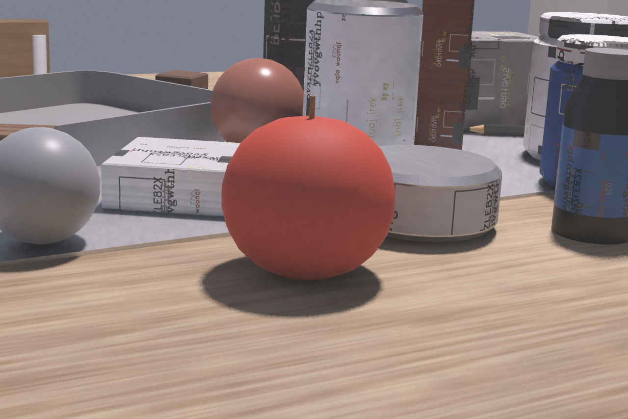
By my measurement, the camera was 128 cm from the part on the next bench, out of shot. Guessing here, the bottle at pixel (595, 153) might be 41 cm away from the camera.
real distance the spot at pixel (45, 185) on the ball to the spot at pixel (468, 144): 39 cm.
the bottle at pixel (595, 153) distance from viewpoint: 52 cm.
